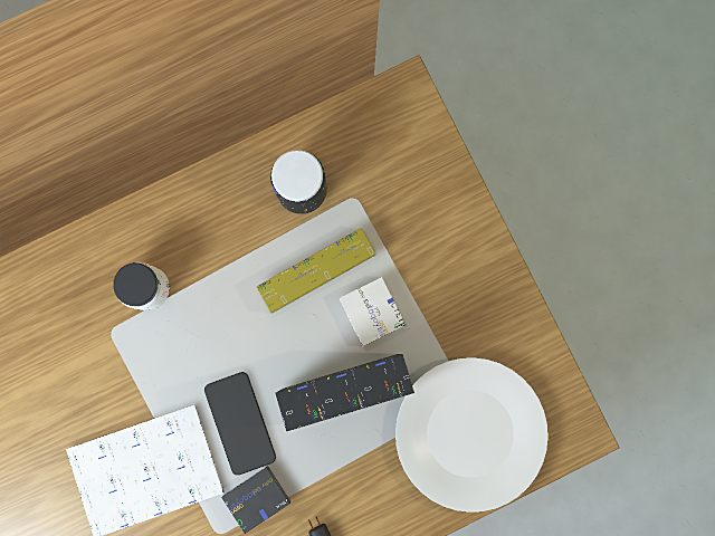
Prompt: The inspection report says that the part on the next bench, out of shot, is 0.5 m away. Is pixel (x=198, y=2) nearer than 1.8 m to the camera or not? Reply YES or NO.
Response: YES.

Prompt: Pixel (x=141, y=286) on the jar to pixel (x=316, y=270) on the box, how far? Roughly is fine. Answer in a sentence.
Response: A straight line from pixel (x=141, y=286) on the jar to pixel (x=316, y=270) on the box would be 0.3 m long.

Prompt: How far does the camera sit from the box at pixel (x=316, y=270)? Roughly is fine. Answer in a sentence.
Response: The box at pixel (x=316, y=270) has a depth from the camera of 1.5 m.

